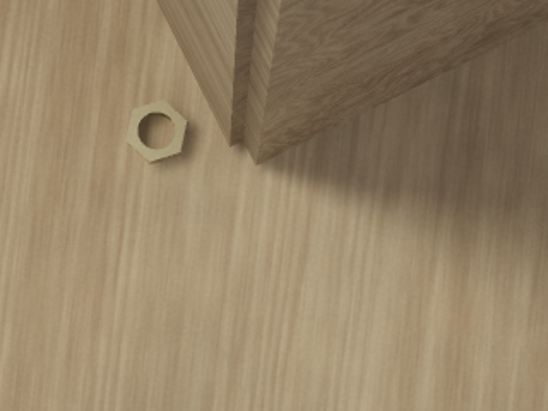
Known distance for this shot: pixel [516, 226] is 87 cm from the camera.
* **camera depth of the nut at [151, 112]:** 86.1 cm
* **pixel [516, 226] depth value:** 87 cm
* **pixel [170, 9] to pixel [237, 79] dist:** 11.9 cm
